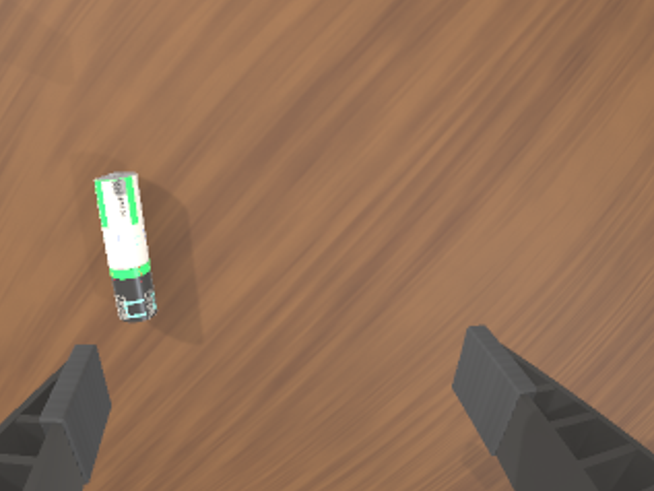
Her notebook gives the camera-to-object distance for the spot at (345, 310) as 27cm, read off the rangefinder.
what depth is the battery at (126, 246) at 21.1cm.
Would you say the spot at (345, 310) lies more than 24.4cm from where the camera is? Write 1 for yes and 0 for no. 1
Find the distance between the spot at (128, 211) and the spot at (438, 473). 31.5cm.
